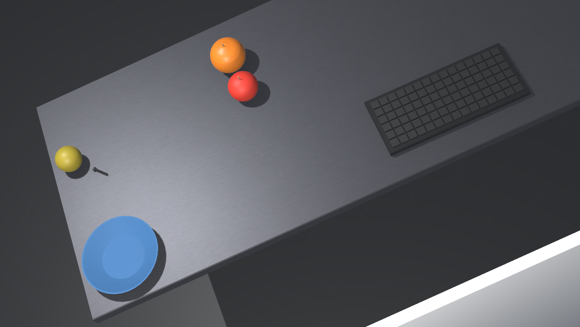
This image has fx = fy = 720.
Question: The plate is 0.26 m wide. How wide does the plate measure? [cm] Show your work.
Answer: Actual size: about 26.0 cm (your figure)
There's nothing to calculate: the width is 26.0 cm.
